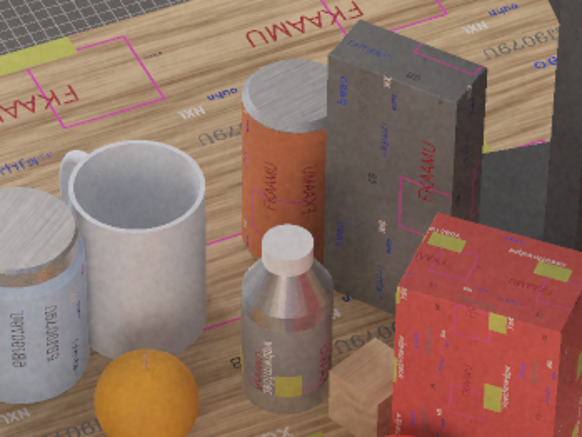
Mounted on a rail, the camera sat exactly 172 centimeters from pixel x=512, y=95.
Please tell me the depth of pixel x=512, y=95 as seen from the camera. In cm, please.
172
